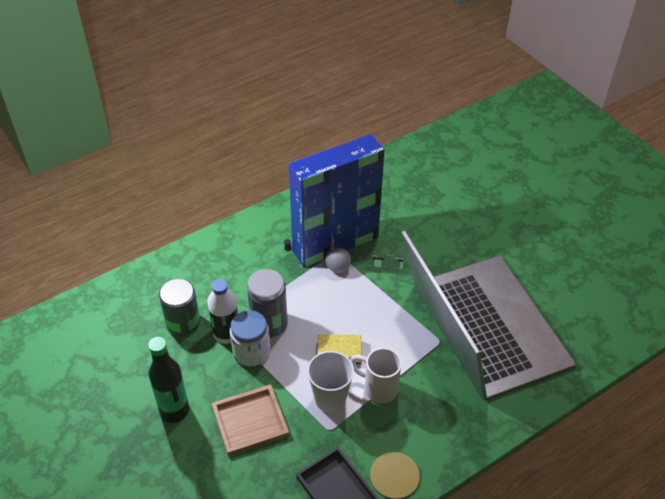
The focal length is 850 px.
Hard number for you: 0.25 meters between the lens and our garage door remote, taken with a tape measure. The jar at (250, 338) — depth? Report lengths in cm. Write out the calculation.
Actual span: about 11.5 cm
Edges: (247, 310), (252, 365)
Span in the image = sqrt((252 - 247)^2 + (365 - 310)^2) = 55 px
Depth = focal length * actual span / span in the image = 850 * 11.5 / 55 = 177.7 cm
